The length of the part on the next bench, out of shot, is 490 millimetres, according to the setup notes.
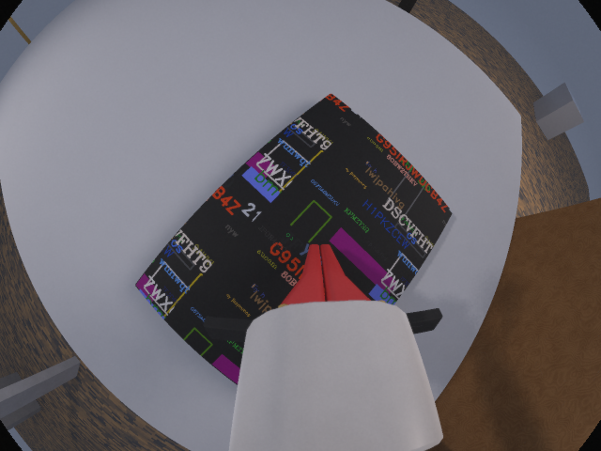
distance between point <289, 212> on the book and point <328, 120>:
81 millimetres
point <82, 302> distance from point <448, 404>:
674 millimetres
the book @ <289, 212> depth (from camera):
149 millimetres
